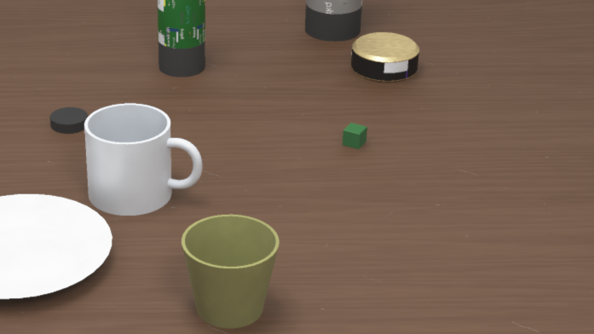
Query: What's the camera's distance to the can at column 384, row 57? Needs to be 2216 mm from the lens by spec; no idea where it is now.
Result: 1599 mm
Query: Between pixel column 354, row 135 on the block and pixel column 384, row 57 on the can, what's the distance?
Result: 179 mm
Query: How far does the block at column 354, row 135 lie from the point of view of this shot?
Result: 1458 mm
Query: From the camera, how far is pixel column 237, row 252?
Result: 1204 mm
